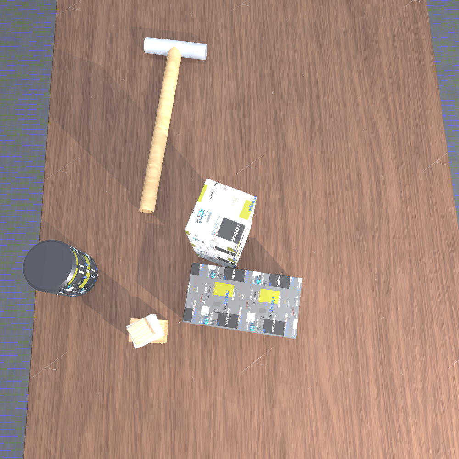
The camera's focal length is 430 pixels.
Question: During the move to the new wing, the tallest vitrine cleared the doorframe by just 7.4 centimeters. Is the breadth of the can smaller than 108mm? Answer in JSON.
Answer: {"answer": true}

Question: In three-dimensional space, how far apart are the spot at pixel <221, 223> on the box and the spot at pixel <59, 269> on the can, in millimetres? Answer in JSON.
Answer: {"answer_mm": 245}

